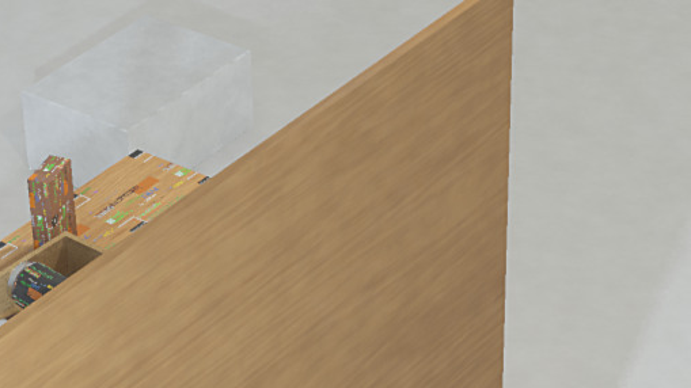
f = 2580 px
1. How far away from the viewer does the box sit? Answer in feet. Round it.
14 ft
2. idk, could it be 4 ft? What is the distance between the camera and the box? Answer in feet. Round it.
14 ft
